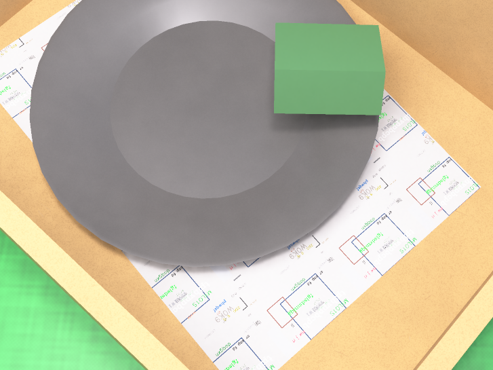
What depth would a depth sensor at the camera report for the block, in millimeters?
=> The depth is 561mm.
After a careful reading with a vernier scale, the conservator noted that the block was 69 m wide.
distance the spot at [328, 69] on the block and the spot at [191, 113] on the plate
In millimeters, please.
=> About 116mm.
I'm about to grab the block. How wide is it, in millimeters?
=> About 69mm, going by the photo. Is 69 m a typo?
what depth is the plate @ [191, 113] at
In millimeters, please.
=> It's roughly 622mm from the lens.
